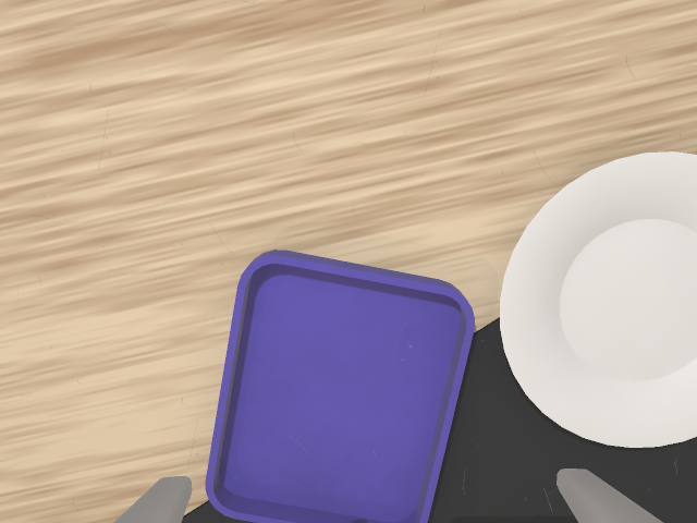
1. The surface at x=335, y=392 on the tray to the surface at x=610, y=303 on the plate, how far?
Approximately 16.6 cm.
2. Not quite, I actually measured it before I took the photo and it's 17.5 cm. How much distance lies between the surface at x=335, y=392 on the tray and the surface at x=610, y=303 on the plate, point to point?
17.5 cm
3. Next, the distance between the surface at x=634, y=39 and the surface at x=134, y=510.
34.6 cm
